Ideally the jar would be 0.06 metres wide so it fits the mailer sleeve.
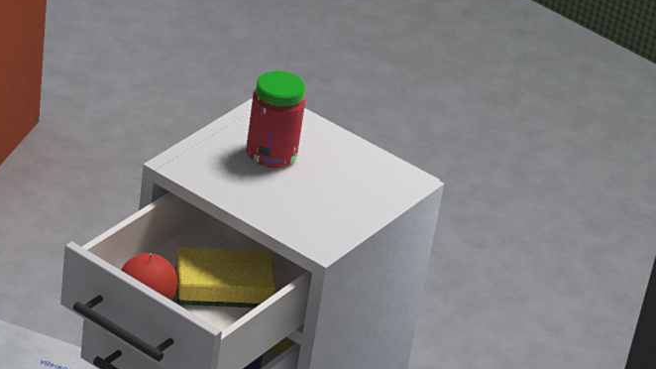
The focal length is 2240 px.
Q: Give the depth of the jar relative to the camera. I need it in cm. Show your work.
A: Real size ≈ 6.2 cm
Edges: (250, 115), (302, 122)
Size in the image = sqrt((302 - 250)^2 + (122 - 115)^2) = 52 px
Distance from the camera = focal length * real size / size in the image = 2240 * 6.2 / 52 = 267.1 cm
